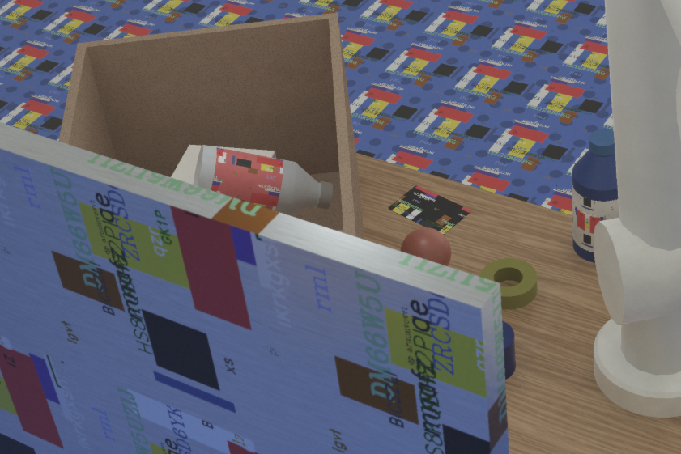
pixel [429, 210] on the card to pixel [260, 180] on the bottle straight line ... 0.8 feet
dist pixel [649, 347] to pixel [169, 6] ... 8.2 feet
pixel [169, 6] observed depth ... 11.9 feet
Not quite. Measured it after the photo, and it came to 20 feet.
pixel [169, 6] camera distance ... 20 feet
